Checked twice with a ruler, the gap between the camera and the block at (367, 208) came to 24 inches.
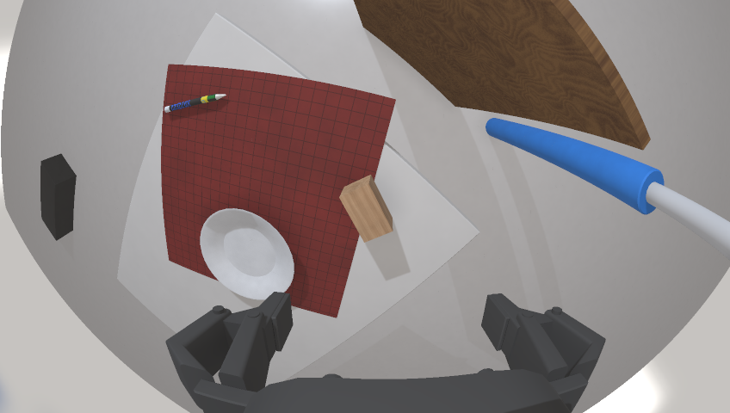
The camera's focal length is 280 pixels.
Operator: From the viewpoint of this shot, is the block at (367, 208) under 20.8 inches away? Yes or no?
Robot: no
